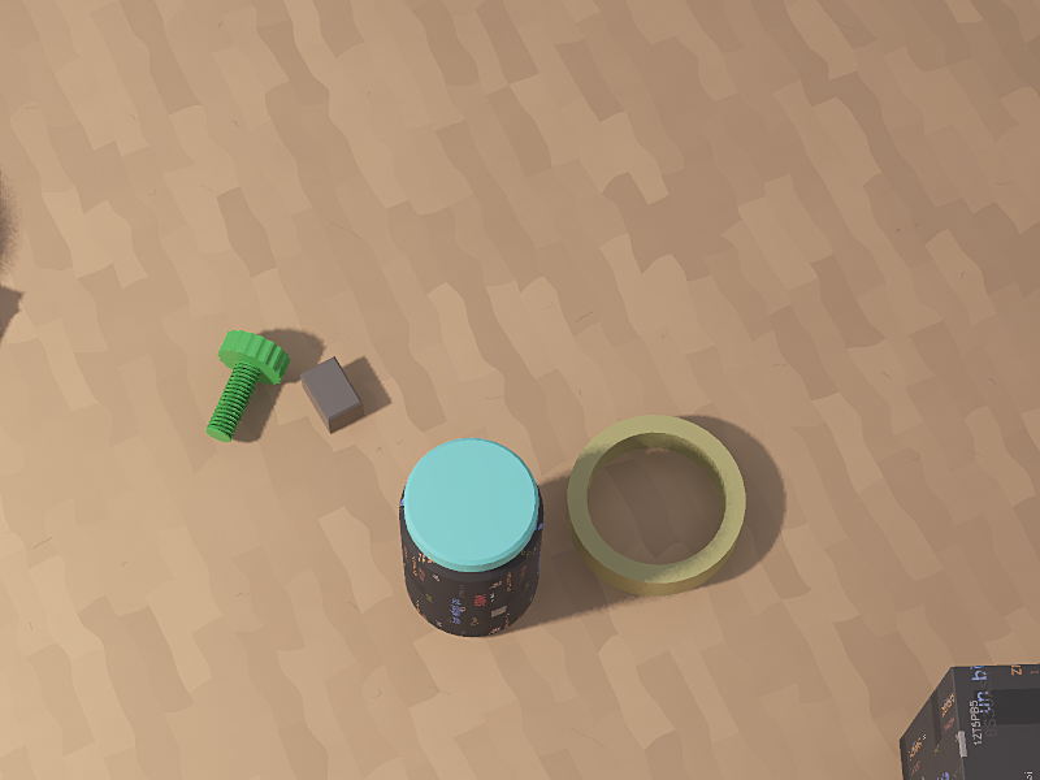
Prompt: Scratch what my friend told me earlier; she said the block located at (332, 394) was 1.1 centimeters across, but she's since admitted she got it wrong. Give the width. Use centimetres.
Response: 2.4

